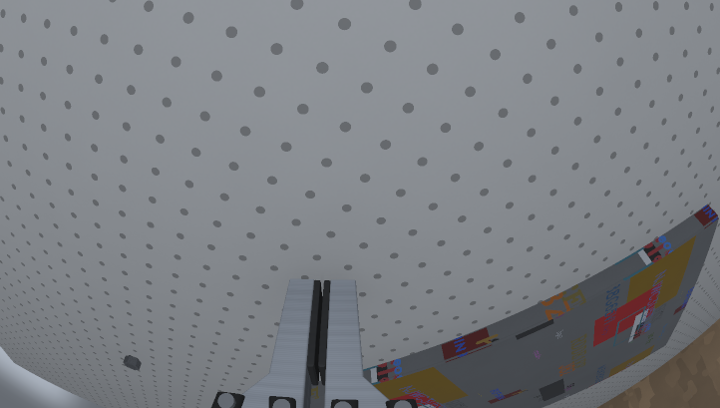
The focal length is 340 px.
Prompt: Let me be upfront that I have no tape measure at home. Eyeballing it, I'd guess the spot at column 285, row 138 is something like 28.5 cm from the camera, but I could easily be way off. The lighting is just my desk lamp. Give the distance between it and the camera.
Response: Roughly 8.1 cm.

